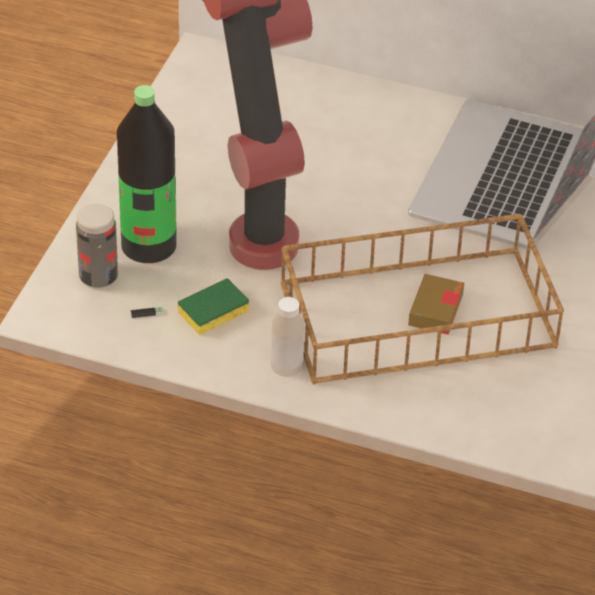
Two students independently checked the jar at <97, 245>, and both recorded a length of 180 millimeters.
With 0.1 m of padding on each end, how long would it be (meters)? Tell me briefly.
That comes to 0.38 m.
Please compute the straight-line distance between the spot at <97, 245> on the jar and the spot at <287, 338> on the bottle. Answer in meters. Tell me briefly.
Straight line: 0.45 m.
